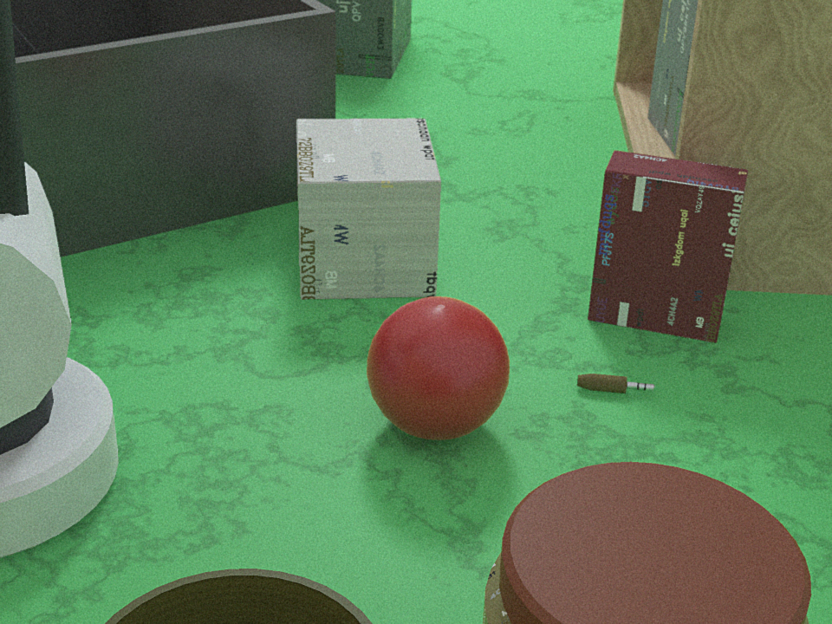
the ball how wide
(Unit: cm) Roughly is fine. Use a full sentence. Width-wise, the ball comes in at 6 cm.
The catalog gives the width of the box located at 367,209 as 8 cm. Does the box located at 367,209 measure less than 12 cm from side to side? yes
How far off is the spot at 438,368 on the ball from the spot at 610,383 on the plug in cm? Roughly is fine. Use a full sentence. The direct distance between the spot at 610,383 on the plug and the spot at 438,368 on the ball works out to 12 cm.
